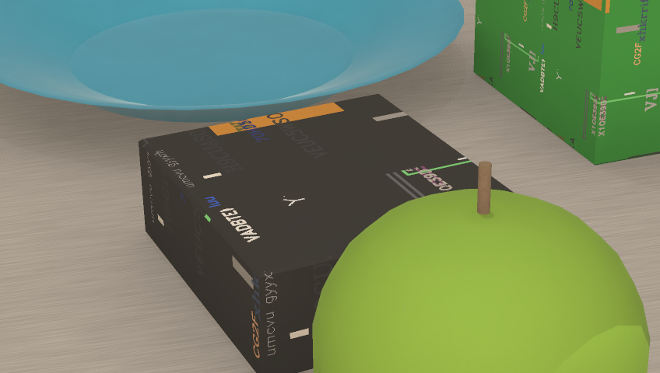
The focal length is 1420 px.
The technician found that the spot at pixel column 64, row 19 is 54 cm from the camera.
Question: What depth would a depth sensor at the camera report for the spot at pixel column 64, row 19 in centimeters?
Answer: 54 cm

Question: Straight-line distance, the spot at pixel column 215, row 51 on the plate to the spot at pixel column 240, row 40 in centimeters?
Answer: 1.5 cm

